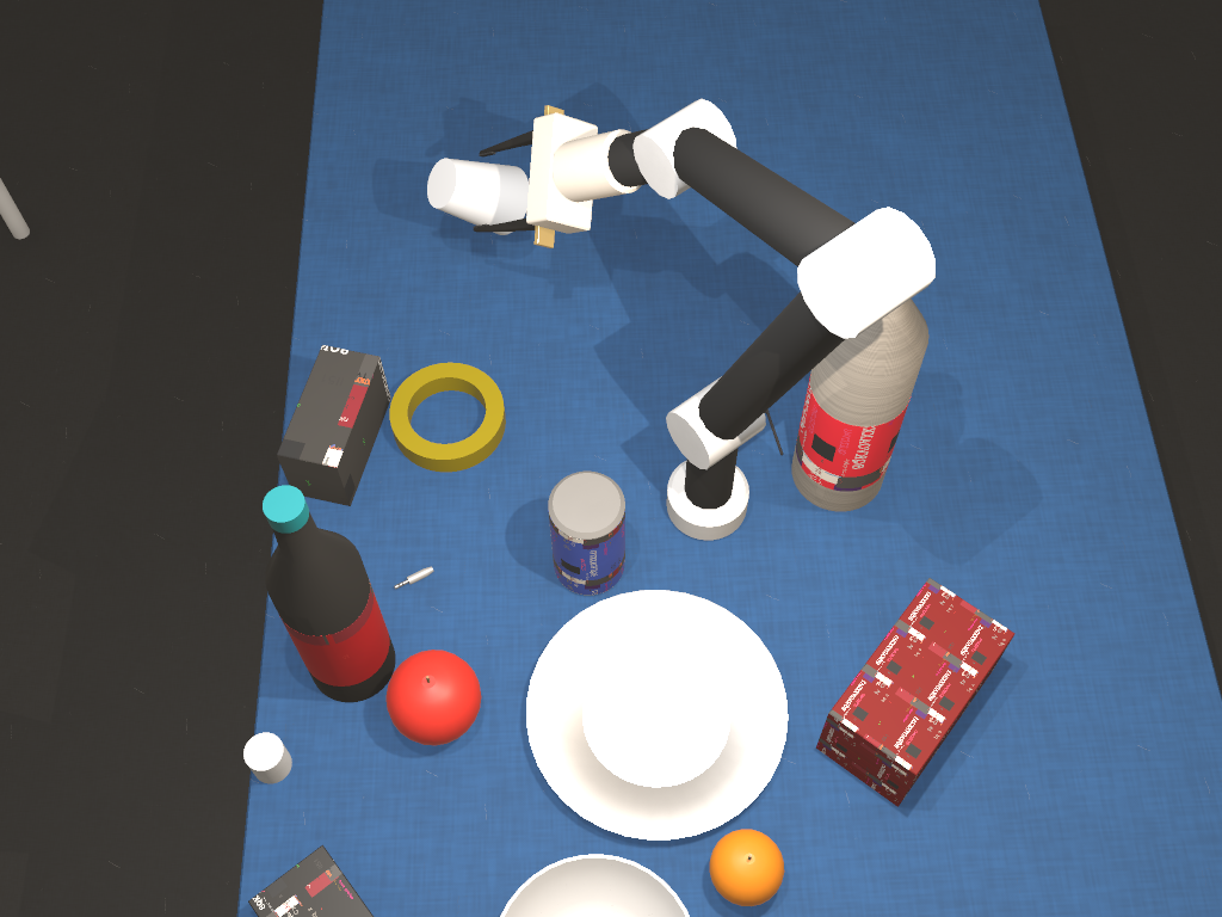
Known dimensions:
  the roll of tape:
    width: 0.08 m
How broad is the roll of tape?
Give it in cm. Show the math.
Real span ≈ 8.0 cm (given)
So the width is 8.0 cm.
